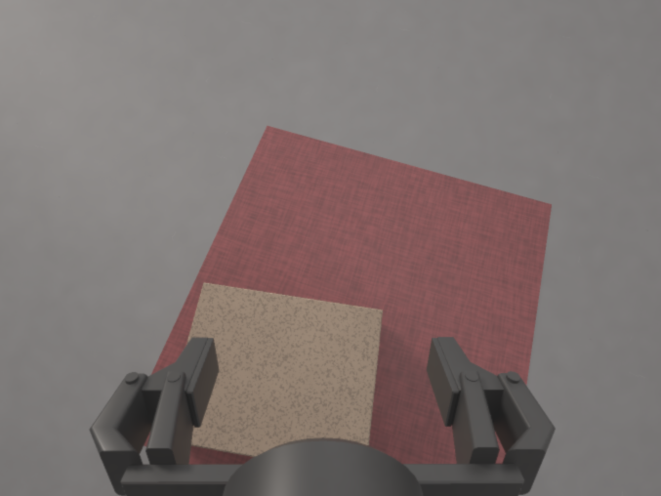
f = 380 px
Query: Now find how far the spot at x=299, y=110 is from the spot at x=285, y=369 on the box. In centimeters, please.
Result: 23 centimeters
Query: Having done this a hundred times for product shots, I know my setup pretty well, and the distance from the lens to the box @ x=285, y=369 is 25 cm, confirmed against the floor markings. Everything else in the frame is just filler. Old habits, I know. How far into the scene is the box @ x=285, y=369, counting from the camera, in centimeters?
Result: 25 centimeters
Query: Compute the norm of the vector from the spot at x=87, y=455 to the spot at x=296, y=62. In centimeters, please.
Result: 38.3 centimeters
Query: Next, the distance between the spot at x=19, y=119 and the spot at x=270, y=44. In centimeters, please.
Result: 25.6 centimeters
